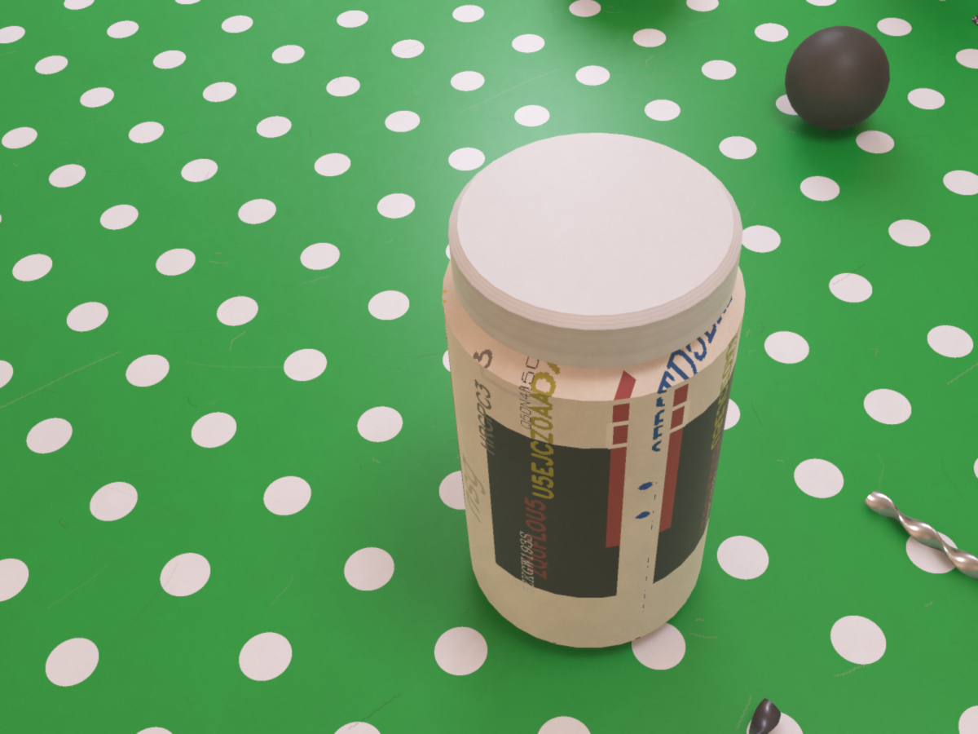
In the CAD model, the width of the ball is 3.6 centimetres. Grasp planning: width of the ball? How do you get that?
Real span: about 3.6 cm (from the question)
So the width is 3.6 cm.
